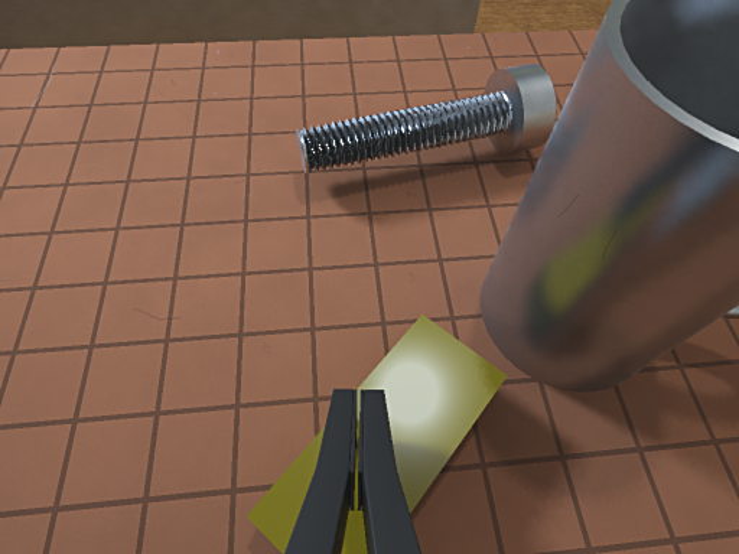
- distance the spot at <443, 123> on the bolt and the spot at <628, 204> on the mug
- 122 mm
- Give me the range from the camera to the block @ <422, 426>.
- 142 mm
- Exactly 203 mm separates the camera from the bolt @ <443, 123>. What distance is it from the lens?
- 203 mm
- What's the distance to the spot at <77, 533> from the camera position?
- 141 mm
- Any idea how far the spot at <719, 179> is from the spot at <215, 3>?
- 558 mm
